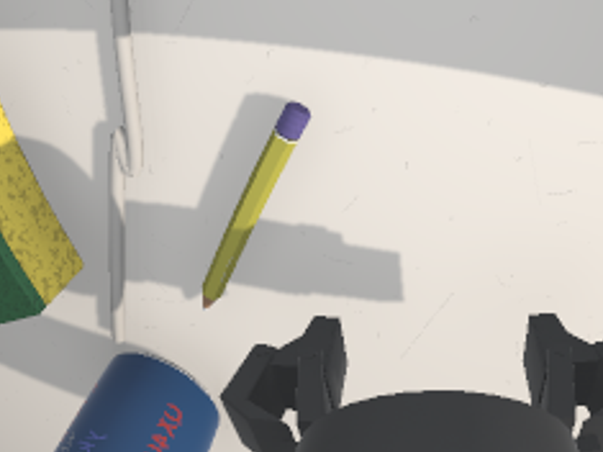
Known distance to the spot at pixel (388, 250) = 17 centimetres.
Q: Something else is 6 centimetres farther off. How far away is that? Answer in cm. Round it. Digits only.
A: 23
